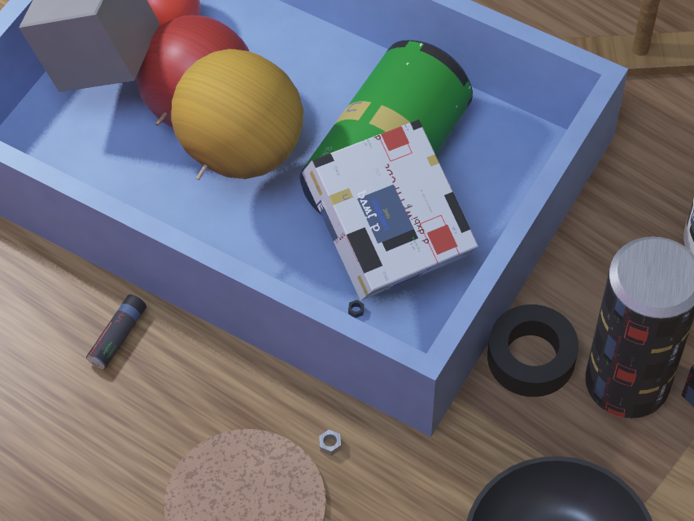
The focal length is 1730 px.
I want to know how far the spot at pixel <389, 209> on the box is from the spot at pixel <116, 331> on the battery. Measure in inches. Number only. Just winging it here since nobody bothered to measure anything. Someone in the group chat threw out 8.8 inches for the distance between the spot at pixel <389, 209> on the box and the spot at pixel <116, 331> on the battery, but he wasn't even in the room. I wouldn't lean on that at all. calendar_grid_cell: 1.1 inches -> 7.5
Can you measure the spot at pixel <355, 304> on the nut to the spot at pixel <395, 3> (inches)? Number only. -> 8.4
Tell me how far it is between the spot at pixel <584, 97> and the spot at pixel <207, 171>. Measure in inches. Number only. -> 10.1
